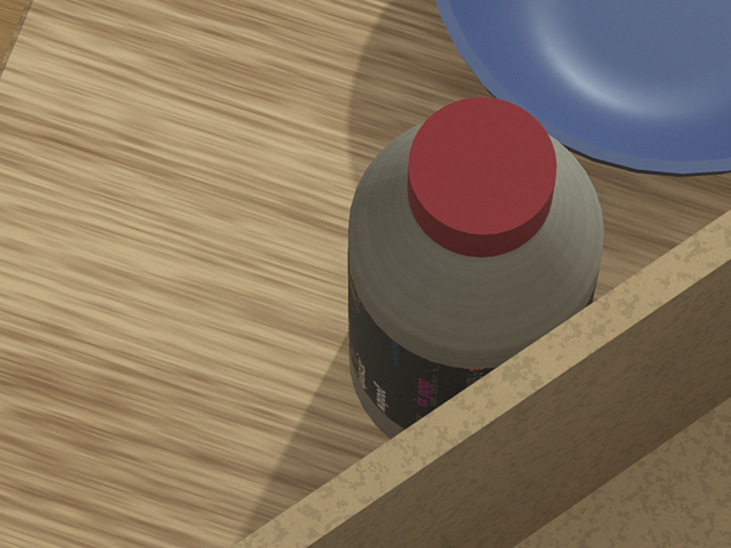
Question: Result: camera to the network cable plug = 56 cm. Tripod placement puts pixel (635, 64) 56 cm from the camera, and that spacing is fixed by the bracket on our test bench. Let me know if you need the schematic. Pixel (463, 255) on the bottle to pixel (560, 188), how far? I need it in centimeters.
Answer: 2

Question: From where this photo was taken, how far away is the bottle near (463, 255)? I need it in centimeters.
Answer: 46.9

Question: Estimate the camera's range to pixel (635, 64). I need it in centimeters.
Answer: 56

